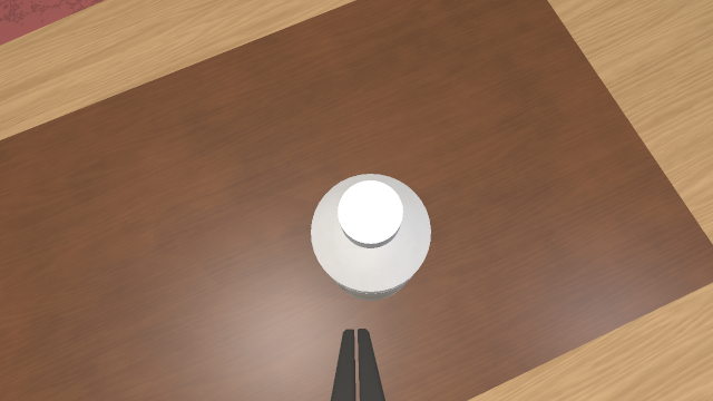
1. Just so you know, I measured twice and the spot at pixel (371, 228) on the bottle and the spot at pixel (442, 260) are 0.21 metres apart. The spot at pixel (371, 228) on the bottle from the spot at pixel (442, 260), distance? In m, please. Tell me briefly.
It's 0.21 metres, as stated.
